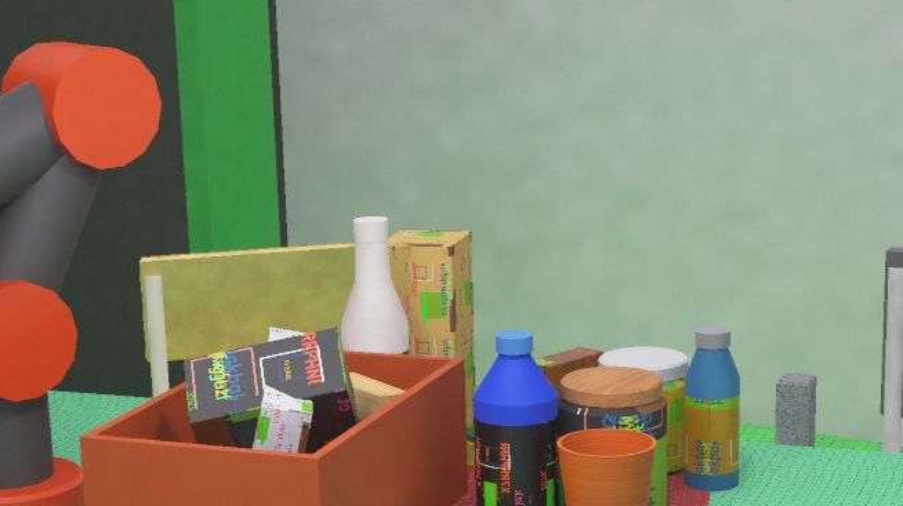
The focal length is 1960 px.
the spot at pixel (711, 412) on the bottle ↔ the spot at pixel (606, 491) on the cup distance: 0.21 meters
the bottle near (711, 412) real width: 0.05 meters
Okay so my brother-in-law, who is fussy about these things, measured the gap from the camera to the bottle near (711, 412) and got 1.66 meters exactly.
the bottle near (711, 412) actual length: 0.14 meters
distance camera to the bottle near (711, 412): 1.66 meters
